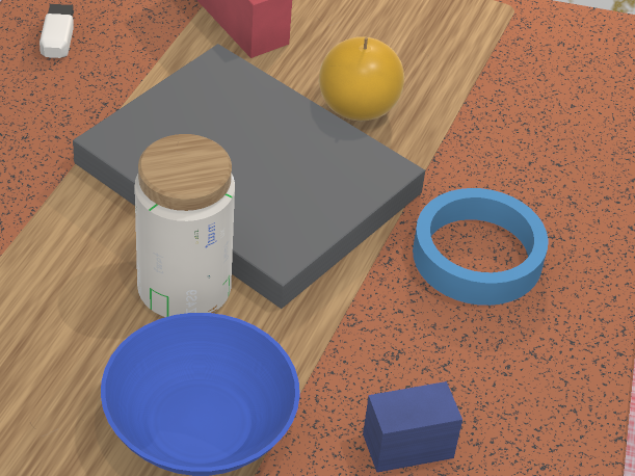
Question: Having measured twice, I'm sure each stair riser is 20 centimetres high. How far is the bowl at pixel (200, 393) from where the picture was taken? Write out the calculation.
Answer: Actual size ≈ 13.0 cm
Edge pixels: (101, 394), (299, 394)
Size in the image = 299 − 101 = 198 px
Focal length ≈ 1500 px
Distance = focal length × actual size ÷ size in the image = 1500 × 13.0 ÷ 198 = 98.5 cm
